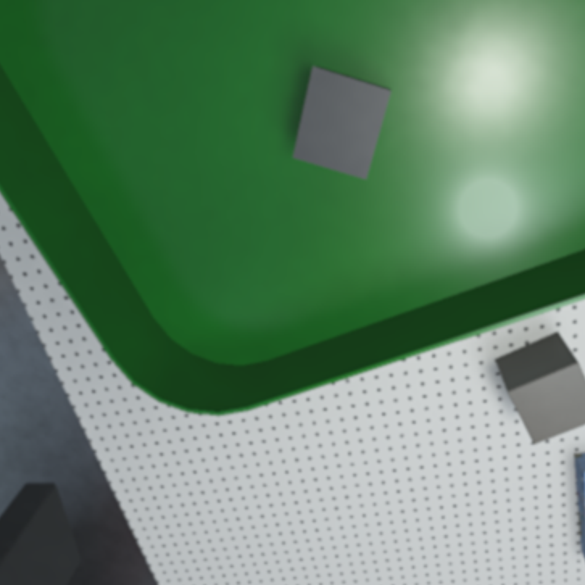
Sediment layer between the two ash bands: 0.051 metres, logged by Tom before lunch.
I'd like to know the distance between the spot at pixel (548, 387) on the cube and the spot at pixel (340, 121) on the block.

Around 0.18 metres

